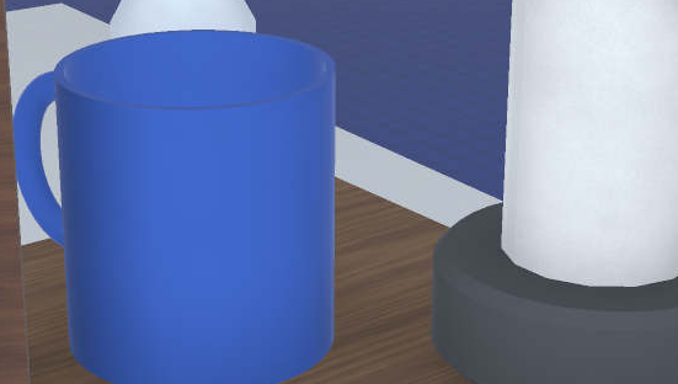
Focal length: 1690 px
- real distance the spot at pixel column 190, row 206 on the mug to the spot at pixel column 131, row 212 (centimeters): 1.8
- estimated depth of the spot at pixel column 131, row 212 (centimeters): 50.1
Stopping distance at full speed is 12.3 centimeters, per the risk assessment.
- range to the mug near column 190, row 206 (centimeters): 49.6
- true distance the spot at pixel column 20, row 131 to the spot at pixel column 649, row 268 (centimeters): 21.5
